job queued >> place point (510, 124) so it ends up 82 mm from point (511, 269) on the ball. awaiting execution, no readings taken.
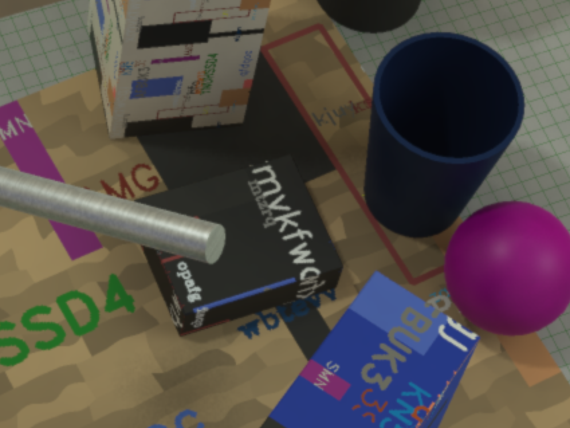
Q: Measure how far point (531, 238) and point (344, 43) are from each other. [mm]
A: around 180 mm
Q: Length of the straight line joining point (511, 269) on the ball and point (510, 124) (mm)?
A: around 71 mm
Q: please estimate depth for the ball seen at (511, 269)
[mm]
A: around 1139 mm
